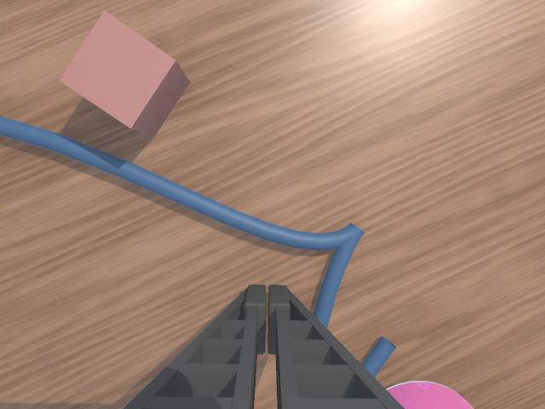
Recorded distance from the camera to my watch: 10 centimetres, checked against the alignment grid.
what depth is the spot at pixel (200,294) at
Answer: About 12.7 centimetres
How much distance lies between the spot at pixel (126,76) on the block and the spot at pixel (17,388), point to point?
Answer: About 11.9 centimetres
